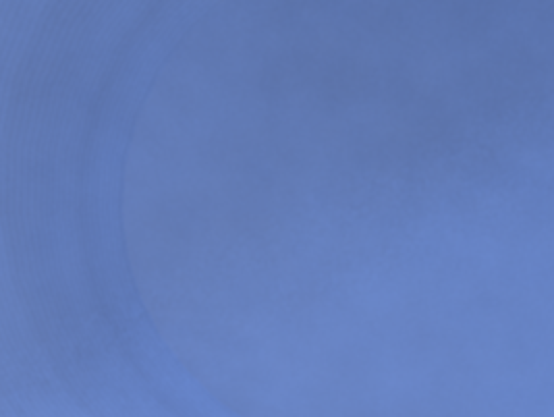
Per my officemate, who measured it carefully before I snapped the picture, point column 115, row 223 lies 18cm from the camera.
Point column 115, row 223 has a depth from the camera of 18cm.
